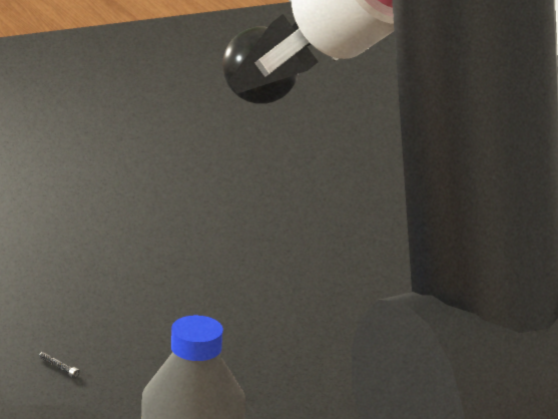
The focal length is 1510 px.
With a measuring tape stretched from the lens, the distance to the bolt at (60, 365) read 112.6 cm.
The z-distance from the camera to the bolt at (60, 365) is 112.6 cm.
